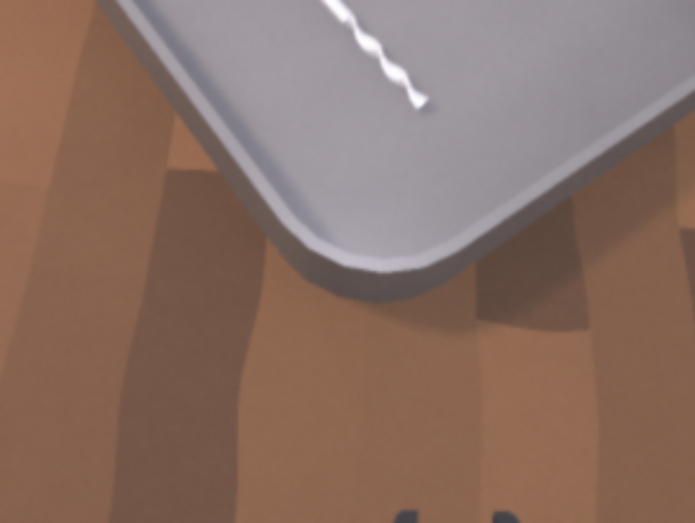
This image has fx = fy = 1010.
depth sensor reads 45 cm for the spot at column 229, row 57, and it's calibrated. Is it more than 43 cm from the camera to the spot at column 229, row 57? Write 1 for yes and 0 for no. 1
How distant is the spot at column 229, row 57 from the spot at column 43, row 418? 17.2 cm
